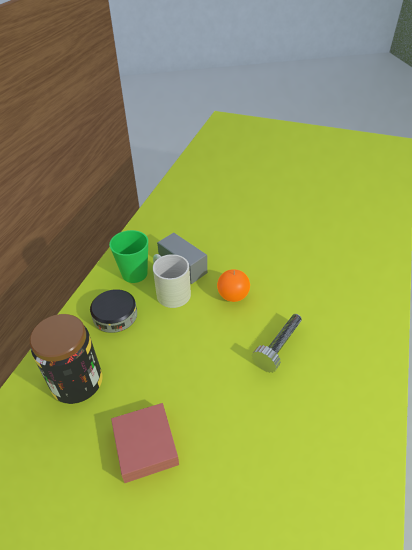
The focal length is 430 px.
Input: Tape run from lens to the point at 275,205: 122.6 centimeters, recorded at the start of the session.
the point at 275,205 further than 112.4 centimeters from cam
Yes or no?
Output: yes
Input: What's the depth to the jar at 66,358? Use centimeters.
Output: 70.9 centimeters
